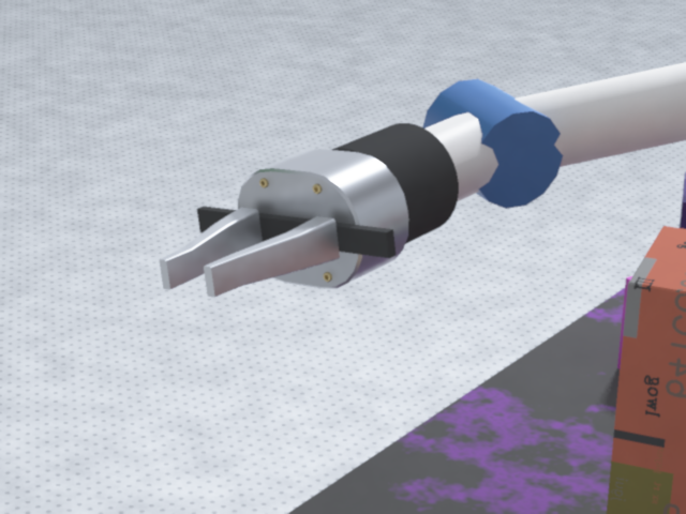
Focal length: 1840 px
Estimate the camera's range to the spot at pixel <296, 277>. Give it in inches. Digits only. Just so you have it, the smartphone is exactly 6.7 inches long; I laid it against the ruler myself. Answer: 35.7
